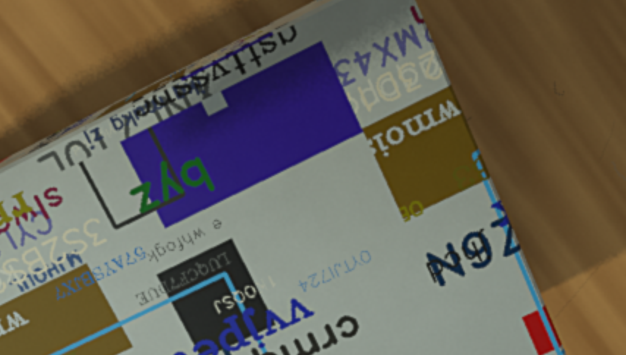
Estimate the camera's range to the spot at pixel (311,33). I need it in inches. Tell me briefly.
Maybe 5.8 inches.
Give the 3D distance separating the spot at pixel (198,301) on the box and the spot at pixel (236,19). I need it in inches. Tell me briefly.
2.9 inches
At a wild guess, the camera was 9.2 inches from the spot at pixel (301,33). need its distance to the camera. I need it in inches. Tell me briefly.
Somewhere near 5.8 inches.
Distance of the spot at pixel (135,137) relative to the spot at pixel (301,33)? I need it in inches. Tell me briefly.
1.4 inches or so.
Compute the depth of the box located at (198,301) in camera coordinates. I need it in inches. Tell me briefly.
Around 6.1 inches.
